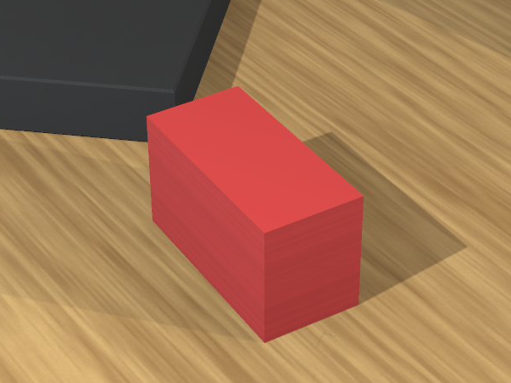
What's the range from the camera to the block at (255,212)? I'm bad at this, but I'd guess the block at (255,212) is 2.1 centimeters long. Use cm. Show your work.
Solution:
Real span ≈ 7.5 cm
Edge pixels: (167, 109), (349, 308)
Span in pixels = √((349 − 167)² + (308 − 109)²) = 270 px
Focal length ≈ 1500 px
Distance from the camera = focal length × real span / span in pixels = 1500 × 7.5 / 270 = 41.7 cm
